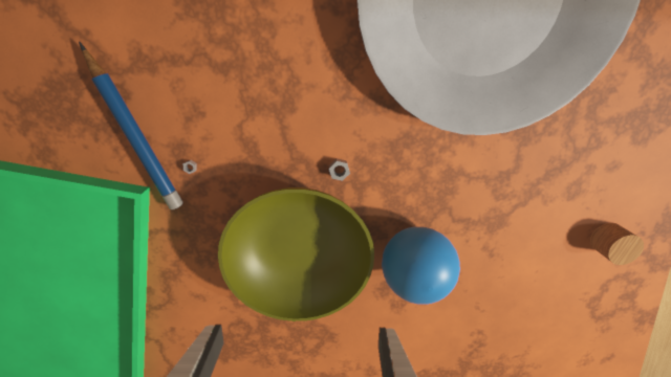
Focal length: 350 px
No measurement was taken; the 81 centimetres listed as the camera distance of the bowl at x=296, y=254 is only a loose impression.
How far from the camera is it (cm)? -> Depth: 33.7 centimetres.
